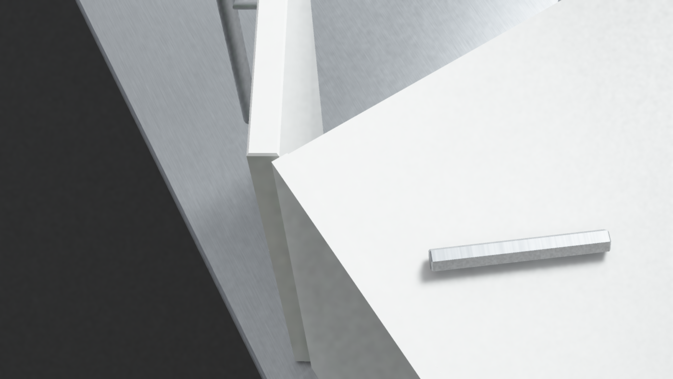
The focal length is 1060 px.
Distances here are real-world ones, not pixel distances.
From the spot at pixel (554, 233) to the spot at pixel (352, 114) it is 382 mm.
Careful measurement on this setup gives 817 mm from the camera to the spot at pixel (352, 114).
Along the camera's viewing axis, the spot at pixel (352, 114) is 817 mm out.
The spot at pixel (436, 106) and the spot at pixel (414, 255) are 73 mm apart.
